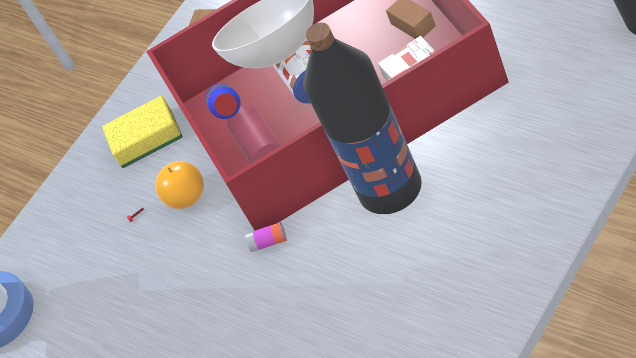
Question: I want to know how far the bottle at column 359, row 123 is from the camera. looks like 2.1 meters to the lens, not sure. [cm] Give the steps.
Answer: True size ~ 8.6 cm
Endpoints: (325, 131), (389, 103)
Apparent size = sqrt((389 - 325)**2 + (131 - 103)**2) = 70 px
Focal length ~ 1420 px
Distance = focal length * true size / apparent size = 1420 * 8.6 / 70 = 174.5 cm
